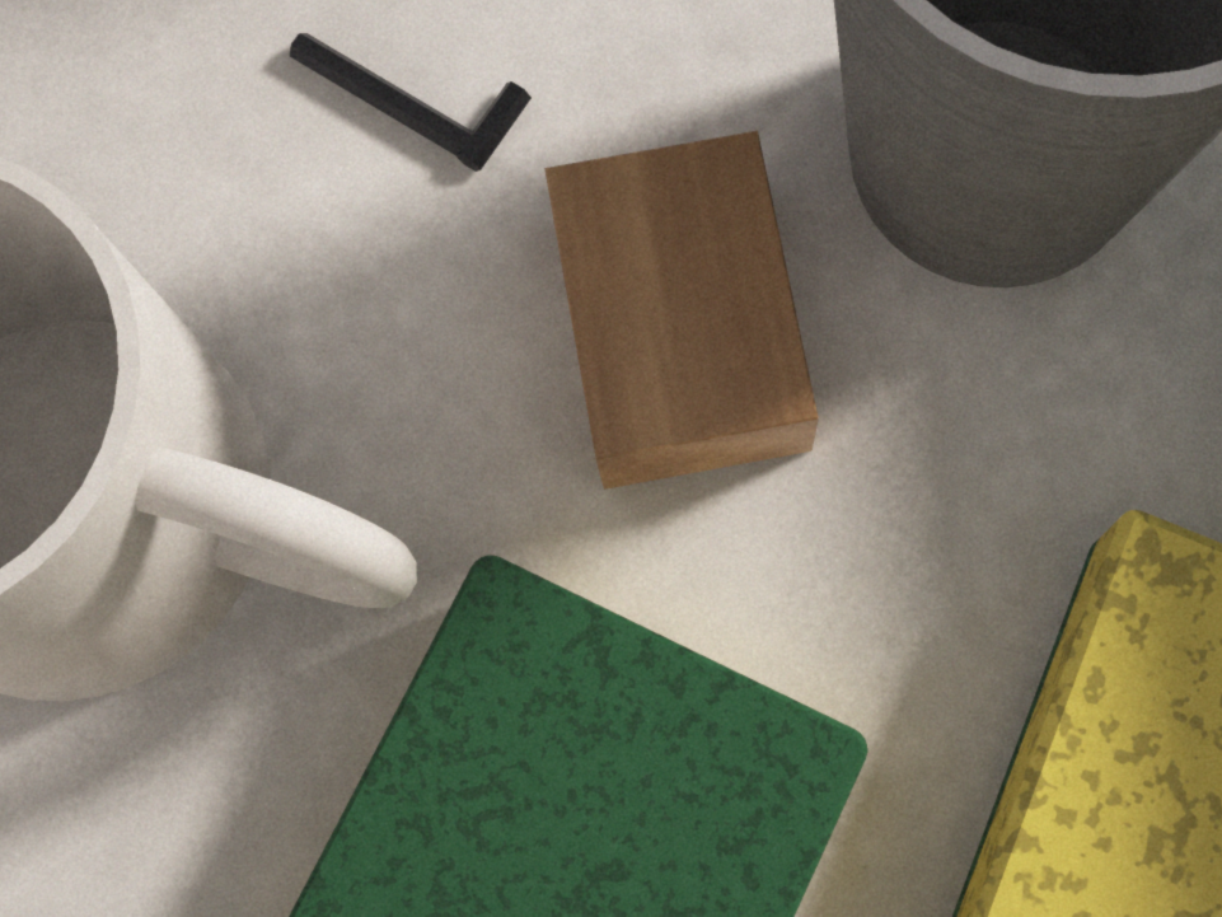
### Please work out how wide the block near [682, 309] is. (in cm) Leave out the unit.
3.8

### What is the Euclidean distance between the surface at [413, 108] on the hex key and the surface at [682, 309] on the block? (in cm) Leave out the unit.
7.1

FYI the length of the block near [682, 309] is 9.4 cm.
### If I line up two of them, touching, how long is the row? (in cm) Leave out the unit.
18.8

